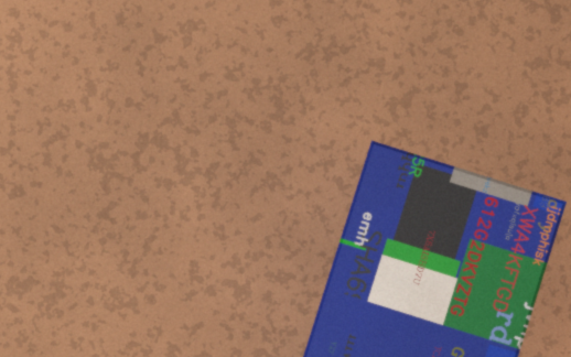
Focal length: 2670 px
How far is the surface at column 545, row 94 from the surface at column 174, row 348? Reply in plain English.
11.7cm or so.
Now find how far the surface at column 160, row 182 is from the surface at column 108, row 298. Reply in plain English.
About 3.3cm, straight-line.
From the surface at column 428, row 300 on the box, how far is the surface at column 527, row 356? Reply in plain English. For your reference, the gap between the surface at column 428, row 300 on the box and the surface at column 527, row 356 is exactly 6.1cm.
No need to estimate: it's 6.1cm.
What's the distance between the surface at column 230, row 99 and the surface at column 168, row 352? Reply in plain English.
I get 6.8cm.
